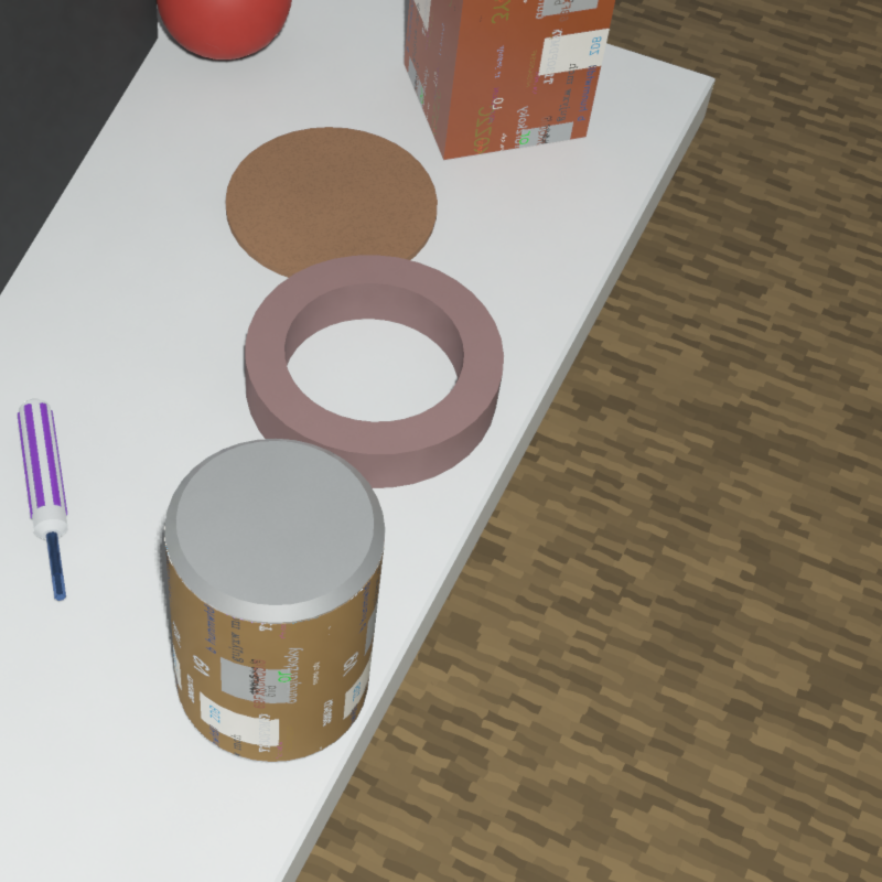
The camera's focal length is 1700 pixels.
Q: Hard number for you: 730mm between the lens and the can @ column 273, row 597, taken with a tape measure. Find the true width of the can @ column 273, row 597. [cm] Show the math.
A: Distance = 73.0 cm (your figure)
Edges: (170, 600), (377, 600)
Size in pixels = 377 − 170 = 207 px
Real size = distance × size in pixels ÷ focal length = 73.0 × 207 ÷ 1700 = 8.9 cm
